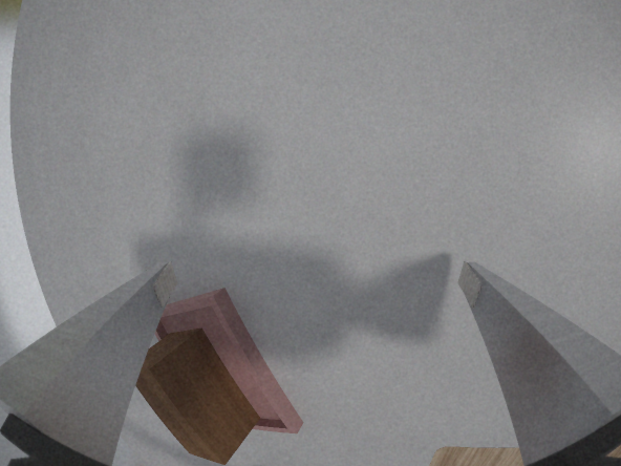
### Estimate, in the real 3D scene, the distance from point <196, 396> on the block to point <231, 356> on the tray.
3.4 centimetres.

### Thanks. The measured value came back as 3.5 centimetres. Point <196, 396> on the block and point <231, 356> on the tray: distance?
3.5 centimetres.

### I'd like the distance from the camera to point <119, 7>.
13.9 centimetres.

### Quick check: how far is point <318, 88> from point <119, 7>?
18.5 centimetres.

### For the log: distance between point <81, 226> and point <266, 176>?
22.2 centimetres.

